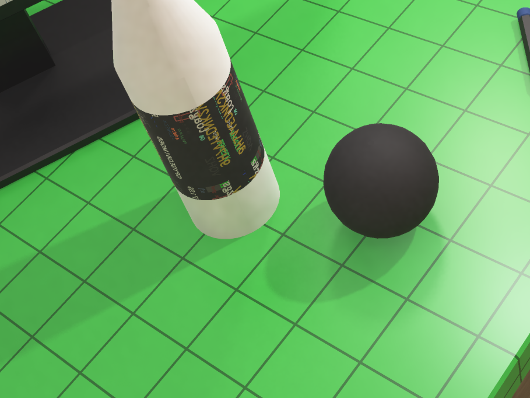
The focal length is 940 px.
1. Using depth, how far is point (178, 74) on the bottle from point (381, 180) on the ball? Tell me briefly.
Just about 12.5 centimetres.
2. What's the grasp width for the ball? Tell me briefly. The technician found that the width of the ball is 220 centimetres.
About 6.5 centimetres, going by the photo. Is 220 centimetres a typo?
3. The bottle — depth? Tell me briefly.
Maybe 48.6 centimetres.
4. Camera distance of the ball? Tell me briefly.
It's roughly 51.3 centimetres from the lens.
